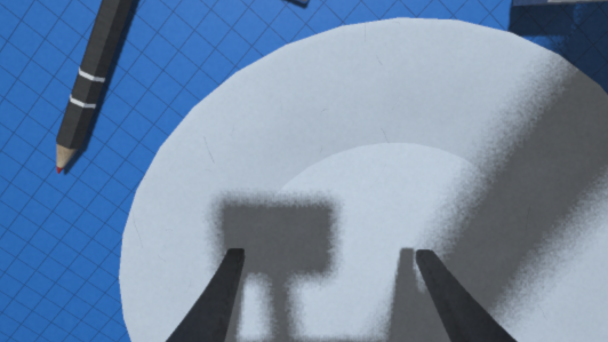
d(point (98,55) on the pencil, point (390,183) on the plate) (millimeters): 126
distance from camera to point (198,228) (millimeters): 170
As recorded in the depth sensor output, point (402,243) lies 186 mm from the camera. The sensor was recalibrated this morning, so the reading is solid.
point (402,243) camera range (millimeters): 186
